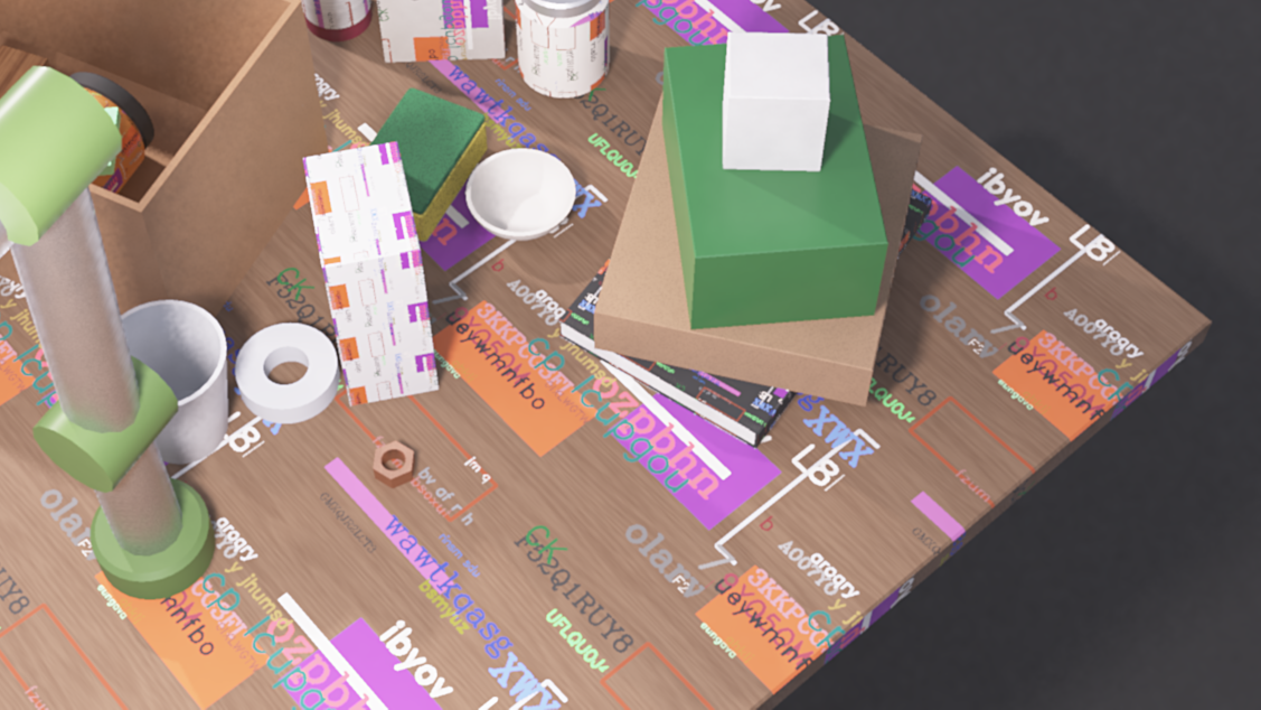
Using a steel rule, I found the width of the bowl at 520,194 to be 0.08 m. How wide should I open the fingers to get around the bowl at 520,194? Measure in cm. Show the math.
Actual size = 8.0 cm (as stated)
So the width is 8.0 cm.
